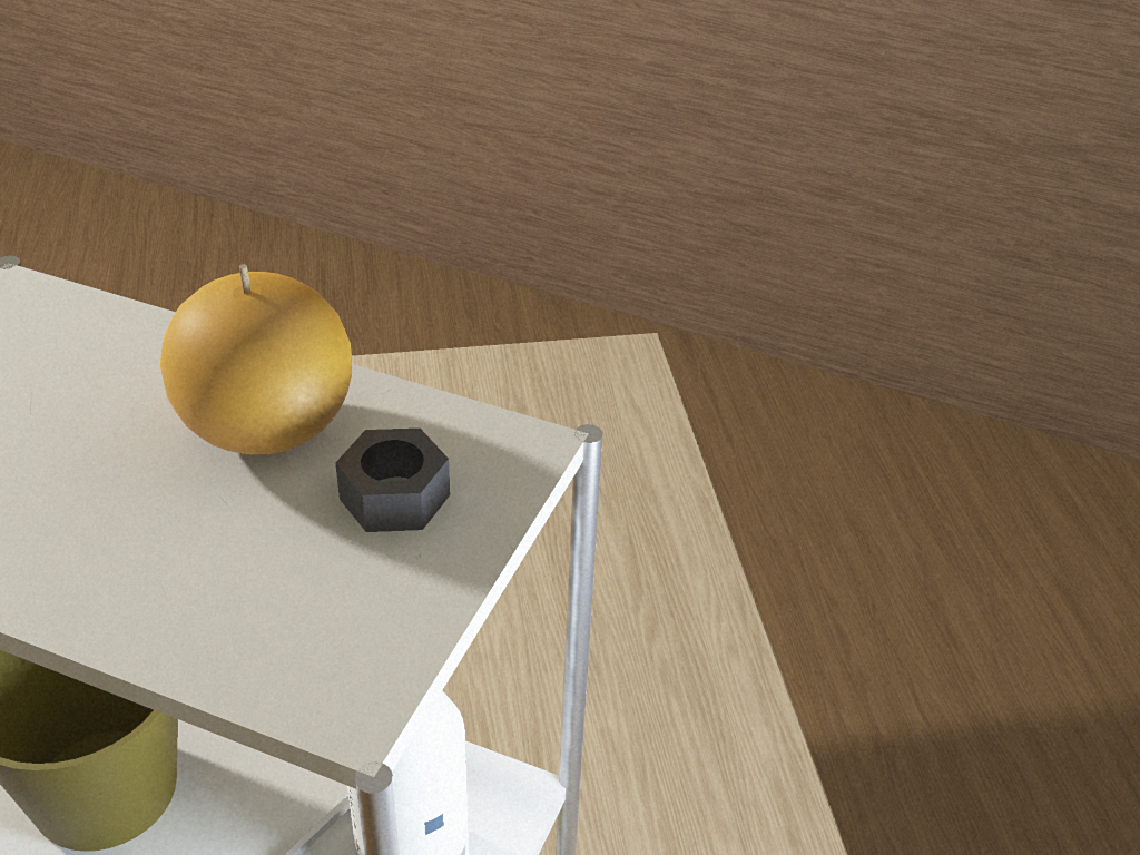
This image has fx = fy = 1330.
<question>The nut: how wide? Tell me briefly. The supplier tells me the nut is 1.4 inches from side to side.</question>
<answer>The true width of the nut is 1.4 inches.</answer>
